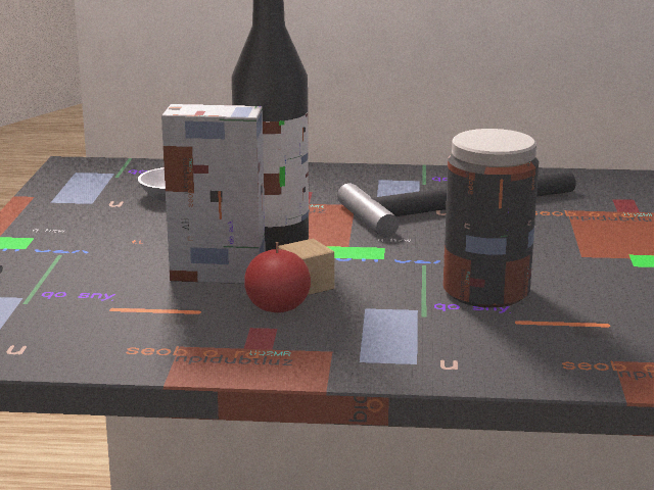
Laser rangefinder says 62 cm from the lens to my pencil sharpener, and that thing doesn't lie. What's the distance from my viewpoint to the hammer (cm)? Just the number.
138.5

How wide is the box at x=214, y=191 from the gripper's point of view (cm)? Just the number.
9.3

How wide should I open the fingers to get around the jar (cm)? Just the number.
8.2

